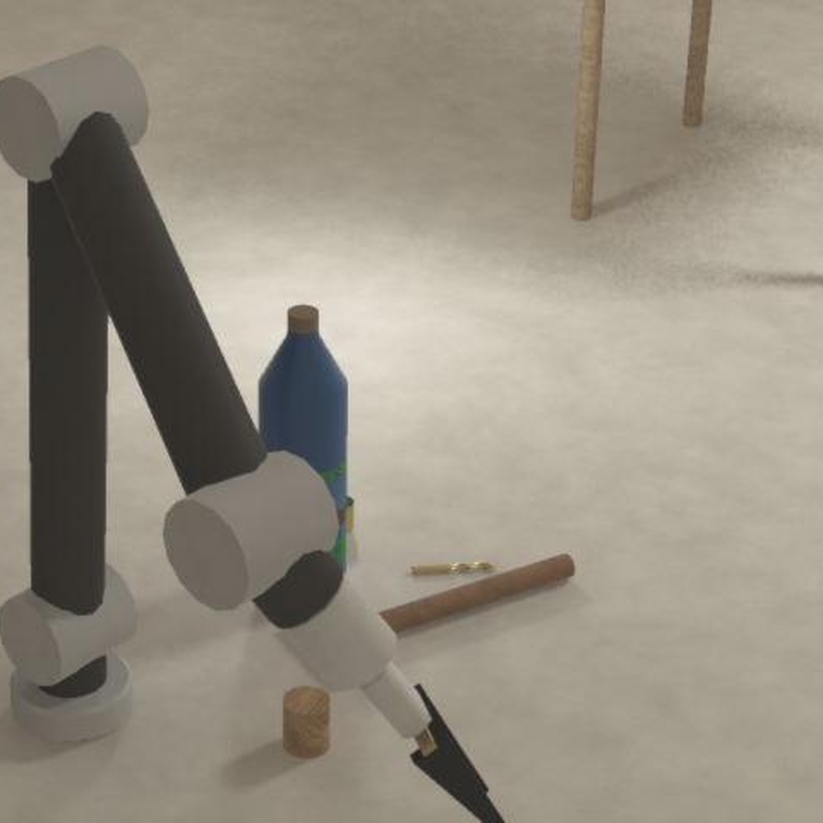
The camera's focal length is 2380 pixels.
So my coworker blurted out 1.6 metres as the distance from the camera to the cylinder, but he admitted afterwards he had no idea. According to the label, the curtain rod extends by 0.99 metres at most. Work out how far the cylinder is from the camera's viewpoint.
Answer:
2.15 metres from the camera.
